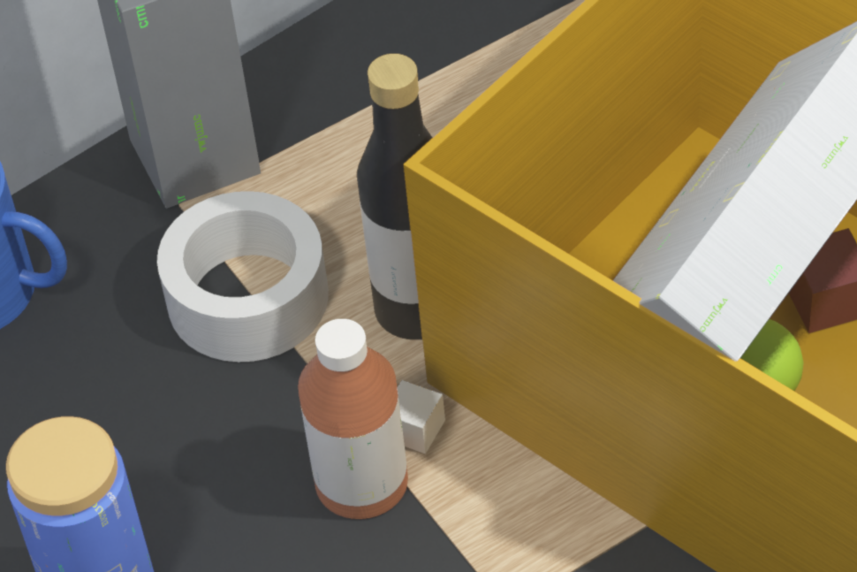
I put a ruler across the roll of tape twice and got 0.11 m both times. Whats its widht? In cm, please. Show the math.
Real size ≈ 11.0 cm (from the question)
Answer: 11.0 cm
